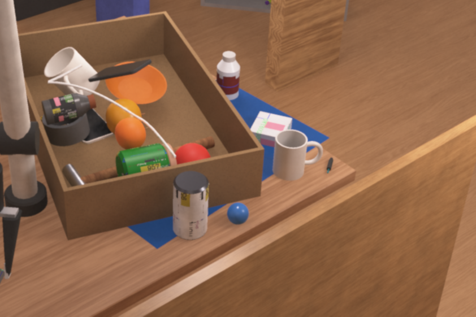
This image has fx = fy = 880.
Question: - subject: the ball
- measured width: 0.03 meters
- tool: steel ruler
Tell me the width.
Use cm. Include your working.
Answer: True size ~ 3.0 cm (as stated)
There's nothing to calculate: the width is 3.0 cm.
